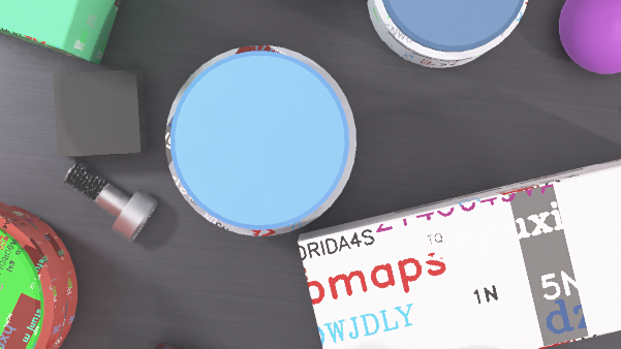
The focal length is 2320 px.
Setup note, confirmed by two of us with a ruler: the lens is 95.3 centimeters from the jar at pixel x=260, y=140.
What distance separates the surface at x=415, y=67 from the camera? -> approximately 105.3 centimeters
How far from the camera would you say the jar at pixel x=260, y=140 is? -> 95.3 centimeters
